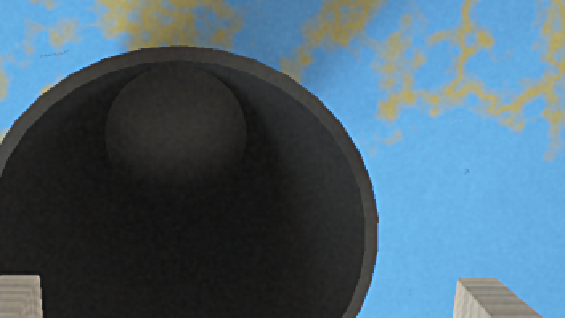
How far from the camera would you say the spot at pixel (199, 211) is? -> 0.233 metres
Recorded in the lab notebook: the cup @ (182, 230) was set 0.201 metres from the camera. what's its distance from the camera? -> 0.201 metres
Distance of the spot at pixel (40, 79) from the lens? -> 0.202 metres
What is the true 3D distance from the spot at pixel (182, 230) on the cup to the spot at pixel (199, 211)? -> 0.014 metres
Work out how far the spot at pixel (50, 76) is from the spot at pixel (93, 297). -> 0.091 metres
